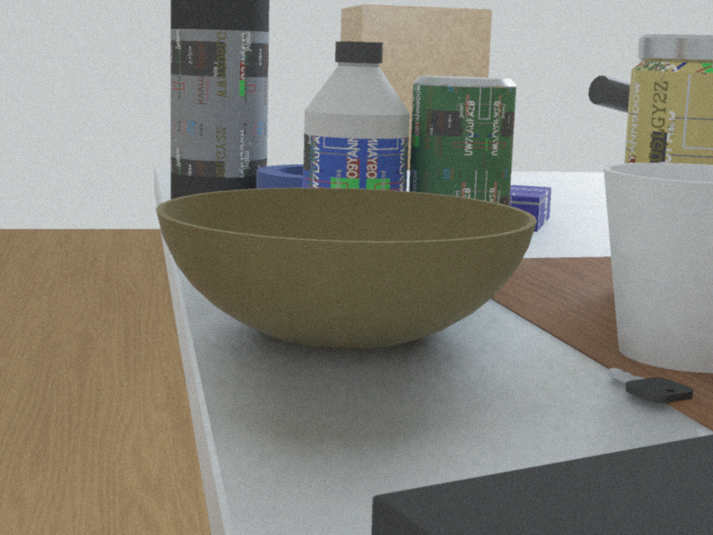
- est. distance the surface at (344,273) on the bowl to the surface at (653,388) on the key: 5.4 inches
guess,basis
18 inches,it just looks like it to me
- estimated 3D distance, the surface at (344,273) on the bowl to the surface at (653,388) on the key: 5.4 inches
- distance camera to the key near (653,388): 18.2 inches
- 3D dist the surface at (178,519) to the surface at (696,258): 63 inches
